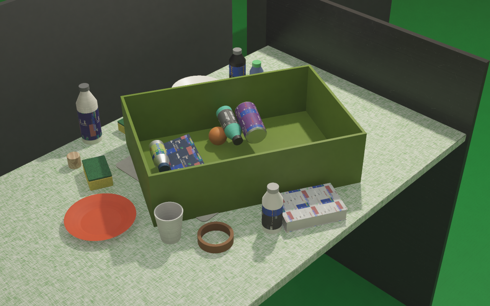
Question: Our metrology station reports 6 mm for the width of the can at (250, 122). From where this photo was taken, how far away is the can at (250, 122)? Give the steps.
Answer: 6 mm can't be right, so I'll go by the picture.
Physical size ≈ 6.3 cm
Endpoints: (241, 127), (260, 118)
Apparent size = √((260 - 241)² + (127 - 118)²) = 21 px
Focal length ≈ 690 px
Depth = focal length · physical size / apparent size = 690 · 6.3 / 21 = 207.0 cm
